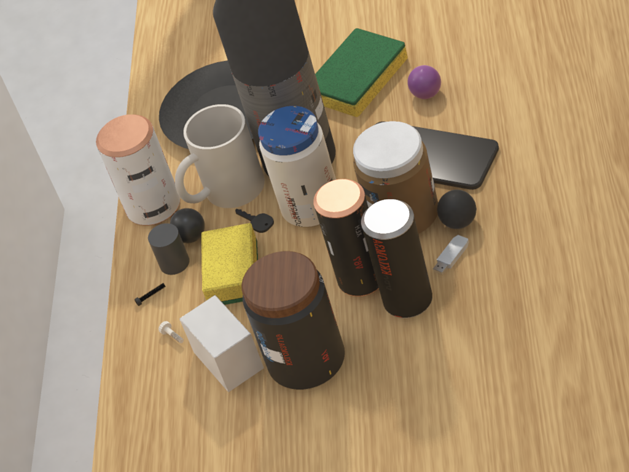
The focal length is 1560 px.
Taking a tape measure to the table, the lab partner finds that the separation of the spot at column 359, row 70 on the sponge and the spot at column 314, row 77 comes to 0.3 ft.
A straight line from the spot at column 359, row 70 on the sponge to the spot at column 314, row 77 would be 0.3 ft long.
